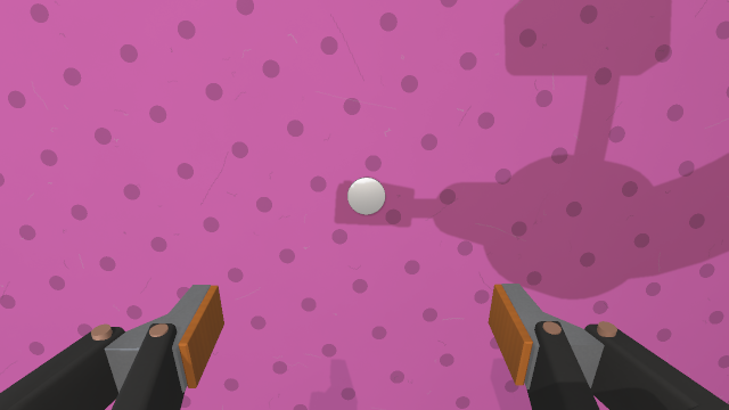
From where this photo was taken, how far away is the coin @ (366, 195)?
~259 mm

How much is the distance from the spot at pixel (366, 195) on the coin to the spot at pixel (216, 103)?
~106 mm

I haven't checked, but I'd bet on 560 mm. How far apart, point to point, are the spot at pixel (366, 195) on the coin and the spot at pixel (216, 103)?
~106 mm

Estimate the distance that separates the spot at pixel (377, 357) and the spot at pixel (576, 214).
~164 mm

